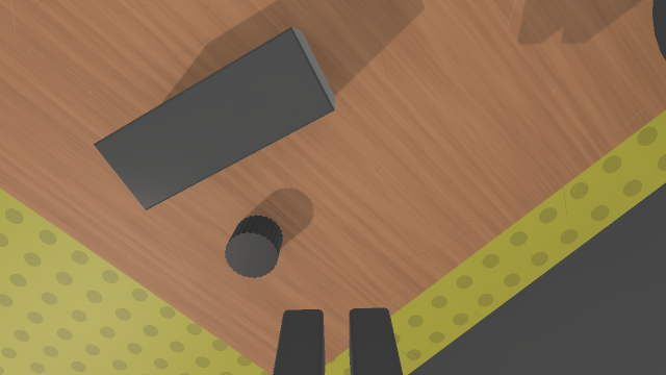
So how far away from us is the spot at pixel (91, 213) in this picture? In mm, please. 190 mm
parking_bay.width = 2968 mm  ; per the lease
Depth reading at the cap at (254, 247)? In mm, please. 175 mm
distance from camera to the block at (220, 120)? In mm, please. 130 mm
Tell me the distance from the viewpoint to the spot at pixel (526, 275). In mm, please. 204 mm
